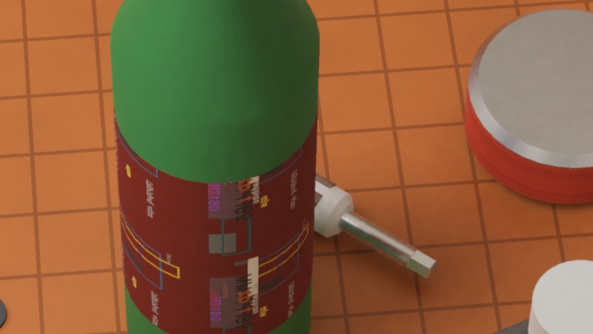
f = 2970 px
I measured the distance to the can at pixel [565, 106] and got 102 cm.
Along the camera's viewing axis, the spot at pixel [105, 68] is 106 cm out.
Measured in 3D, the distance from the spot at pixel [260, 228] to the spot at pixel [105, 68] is 17 cm.
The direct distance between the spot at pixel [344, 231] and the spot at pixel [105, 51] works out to 12 cm.
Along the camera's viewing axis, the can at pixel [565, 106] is 102 cm out.
